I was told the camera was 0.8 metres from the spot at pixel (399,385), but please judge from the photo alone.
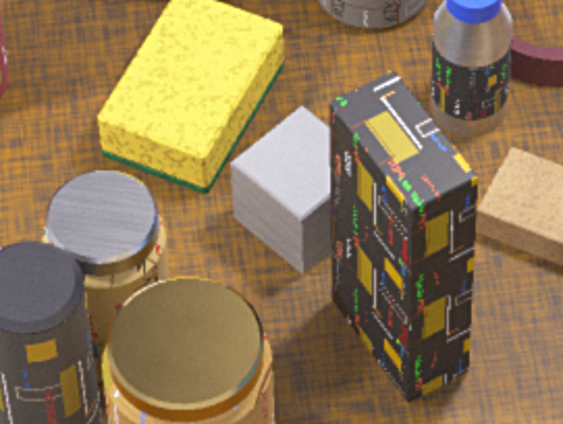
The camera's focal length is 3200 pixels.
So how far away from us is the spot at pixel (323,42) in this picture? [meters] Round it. about 1.8 metres
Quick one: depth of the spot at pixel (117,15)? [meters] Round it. about 1.8 metres
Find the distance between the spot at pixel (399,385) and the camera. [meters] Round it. about 1.6 metres
